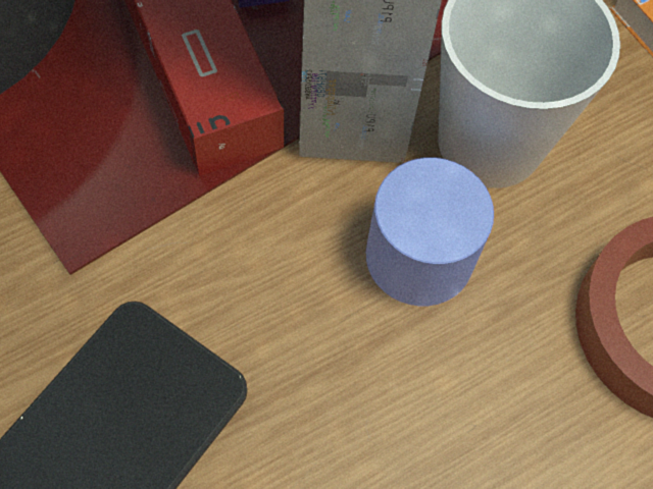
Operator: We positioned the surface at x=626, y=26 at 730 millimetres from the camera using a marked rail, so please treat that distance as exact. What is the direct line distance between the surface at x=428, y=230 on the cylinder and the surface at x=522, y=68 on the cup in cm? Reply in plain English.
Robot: The straight-line distance between the surface at x=428, y=230 on the cylinder and the surface at x=522, y=68 on the cup is 16 centimetres.
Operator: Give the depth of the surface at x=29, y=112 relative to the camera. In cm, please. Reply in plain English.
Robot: The camera sees the surface at x=29, y=112 at a depth of 67.2 centimetres.
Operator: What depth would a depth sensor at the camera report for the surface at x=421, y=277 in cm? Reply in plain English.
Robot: The range from the camera to the surface at x=421, y=277 is 58.5 centimetres.
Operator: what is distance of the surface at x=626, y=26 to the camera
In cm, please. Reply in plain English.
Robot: The camera is separated from the surface at x=626, y=26 by 73 centimetres.
